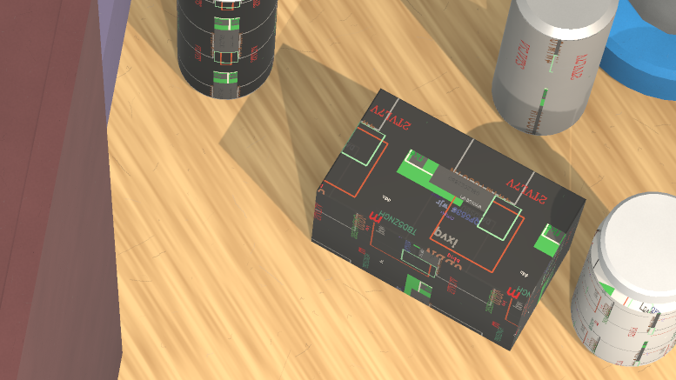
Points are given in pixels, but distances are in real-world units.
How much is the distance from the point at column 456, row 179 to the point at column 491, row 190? approx. 0.02 meters
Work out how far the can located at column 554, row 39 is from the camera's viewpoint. approx. 1.48 meters
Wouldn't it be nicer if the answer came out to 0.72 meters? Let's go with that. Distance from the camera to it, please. approx. 1.48 meters
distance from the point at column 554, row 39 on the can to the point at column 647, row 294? approx. 0.14 meters
